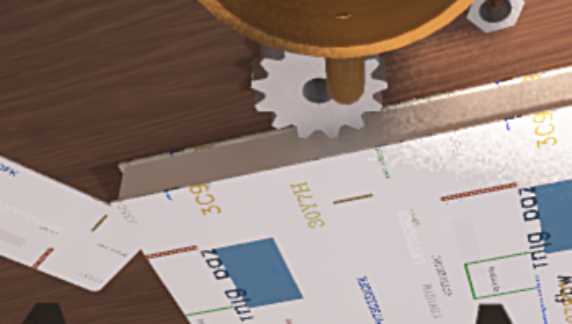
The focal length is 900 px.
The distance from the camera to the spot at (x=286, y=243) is 34.5 cm.
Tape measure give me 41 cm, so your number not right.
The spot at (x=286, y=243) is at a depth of 41 cm.
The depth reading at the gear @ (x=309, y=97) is 36.2 cm.
